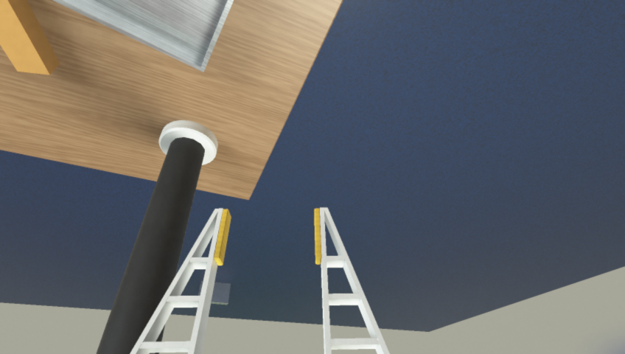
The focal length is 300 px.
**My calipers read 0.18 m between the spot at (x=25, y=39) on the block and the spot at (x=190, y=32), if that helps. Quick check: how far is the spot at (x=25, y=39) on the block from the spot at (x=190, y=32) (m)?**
0.18 m

